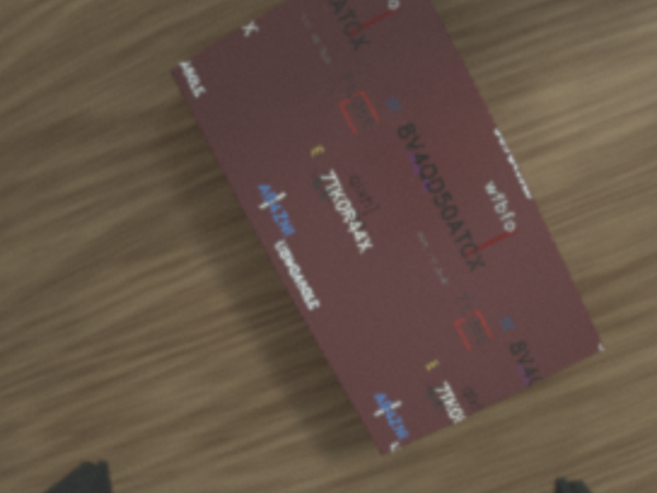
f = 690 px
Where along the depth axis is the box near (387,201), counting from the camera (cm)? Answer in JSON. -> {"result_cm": 35.7}
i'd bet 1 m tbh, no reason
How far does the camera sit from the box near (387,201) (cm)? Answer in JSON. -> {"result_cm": 35.7}
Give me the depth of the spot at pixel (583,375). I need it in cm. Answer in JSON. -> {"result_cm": 39.1}
